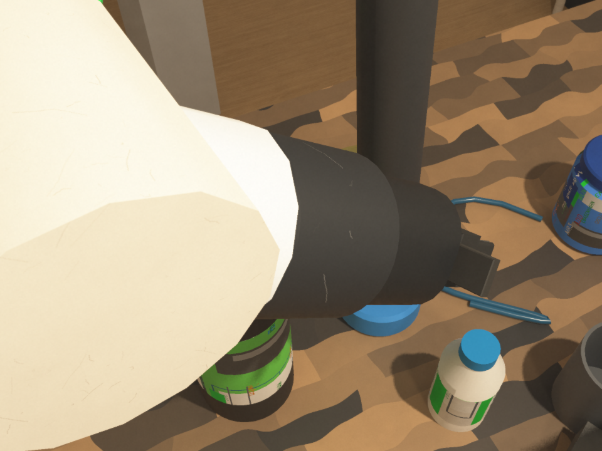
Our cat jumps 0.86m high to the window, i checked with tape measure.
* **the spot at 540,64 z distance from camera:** 0.888m.
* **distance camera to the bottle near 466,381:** 0.531m.
